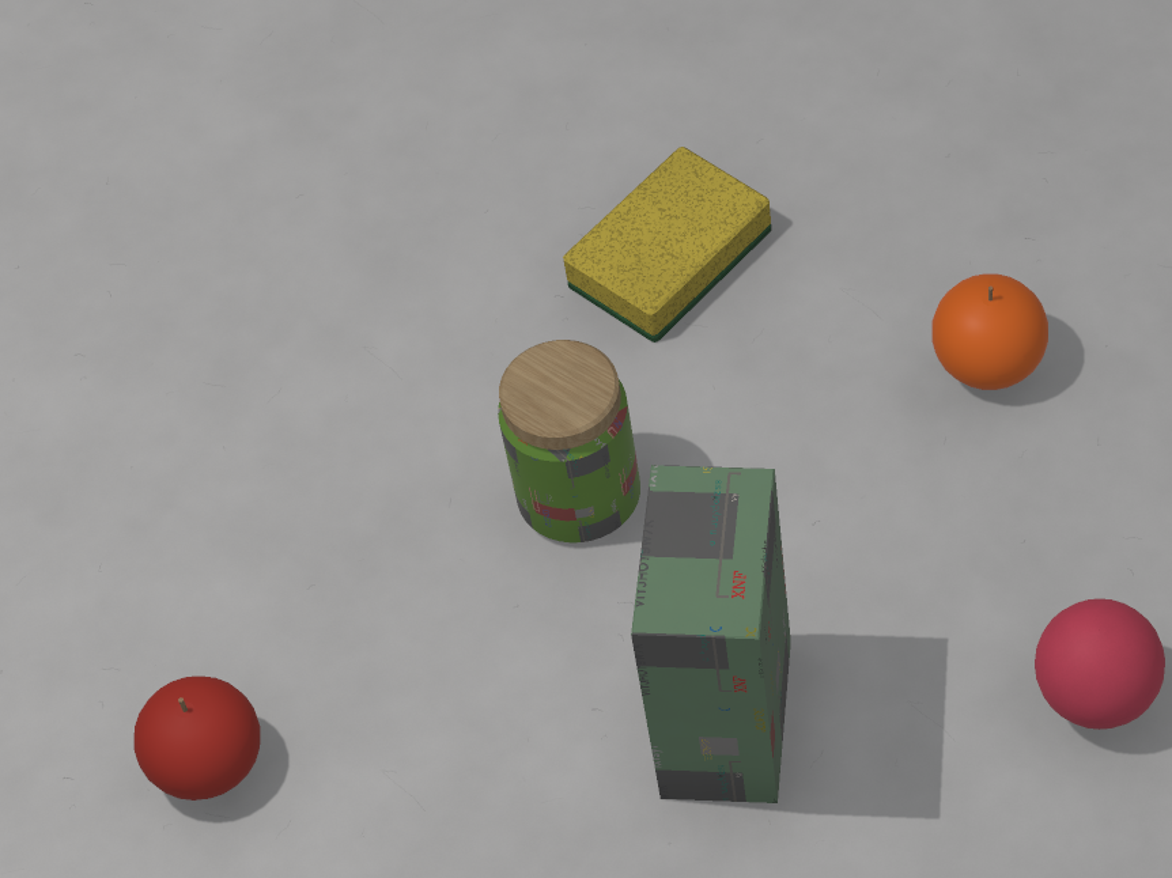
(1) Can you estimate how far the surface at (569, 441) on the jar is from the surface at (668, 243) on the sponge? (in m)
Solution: roughly 0.2 meters
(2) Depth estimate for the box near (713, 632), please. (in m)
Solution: roughly 1.38 meters
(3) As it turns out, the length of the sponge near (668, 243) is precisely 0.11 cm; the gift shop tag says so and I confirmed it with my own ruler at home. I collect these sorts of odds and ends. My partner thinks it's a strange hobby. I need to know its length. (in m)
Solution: That 0.11 cm doesn't fit this picture. I'd estimate 0.11 meters.
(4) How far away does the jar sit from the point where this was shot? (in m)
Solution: roughly 1.53 meters
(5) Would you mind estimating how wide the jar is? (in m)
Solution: roughly 0.07 meters
